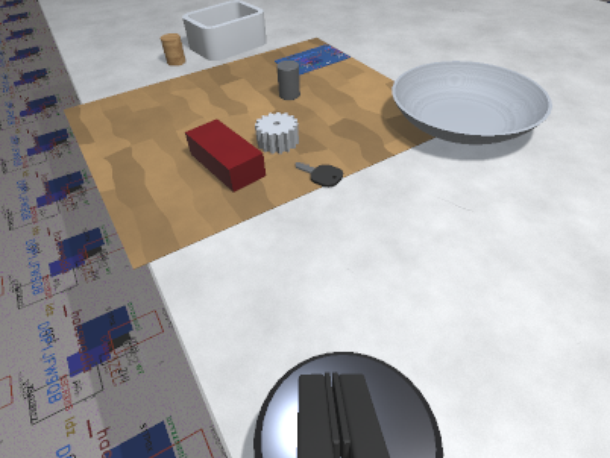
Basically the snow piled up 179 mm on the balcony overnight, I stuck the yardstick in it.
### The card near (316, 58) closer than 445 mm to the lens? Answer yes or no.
no

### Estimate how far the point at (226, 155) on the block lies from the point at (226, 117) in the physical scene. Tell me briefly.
roughly 110 mm

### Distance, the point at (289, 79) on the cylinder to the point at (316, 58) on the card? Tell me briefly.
Roughly 115 mm.

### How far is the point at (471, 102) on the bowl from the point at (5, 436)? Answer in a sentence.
I get 1185 mm.

